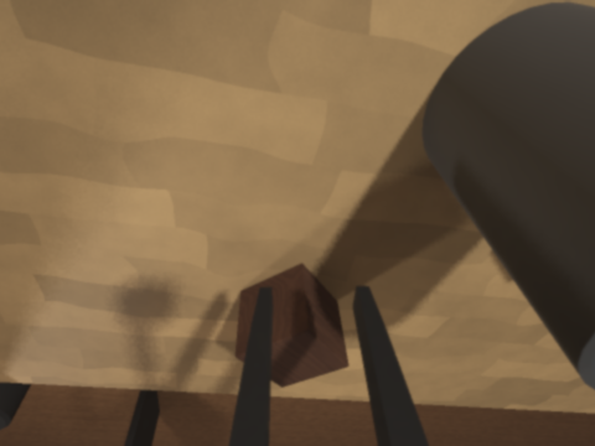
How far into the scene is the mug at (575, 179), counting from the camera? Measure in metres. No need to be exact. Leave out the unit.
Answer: 0.08
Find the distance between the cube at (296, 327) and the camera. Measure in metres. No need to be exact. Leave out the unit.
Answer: 0.19
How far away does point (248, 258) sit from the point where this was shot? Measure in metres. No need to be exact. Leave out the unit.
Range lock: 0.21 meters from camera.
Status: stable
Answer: 0.21
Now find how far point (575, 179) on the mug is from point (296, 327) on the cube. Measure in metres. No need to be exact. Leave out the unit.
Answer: 0.14
